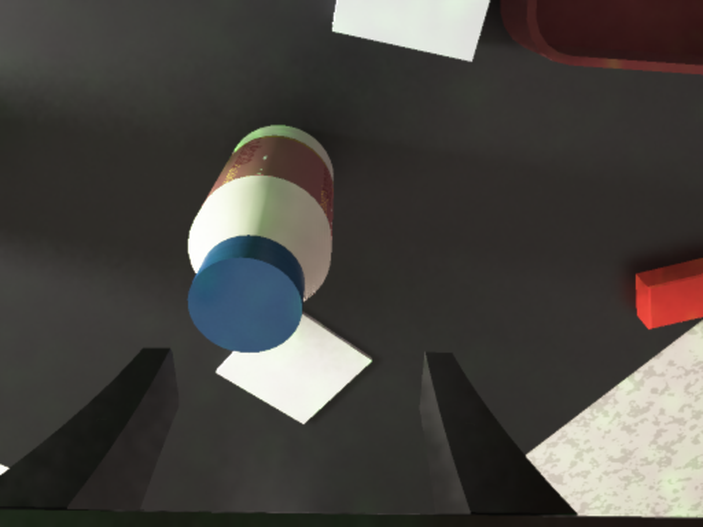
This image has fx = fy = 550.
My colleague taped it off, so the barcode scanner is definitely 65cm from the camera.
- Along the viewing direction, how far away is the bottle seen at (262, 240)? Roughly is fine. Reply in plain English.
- Roughly 15cm.
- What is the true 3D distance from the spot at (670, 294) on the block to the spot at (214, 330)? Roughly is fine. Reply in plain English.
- Roughly 21cm.
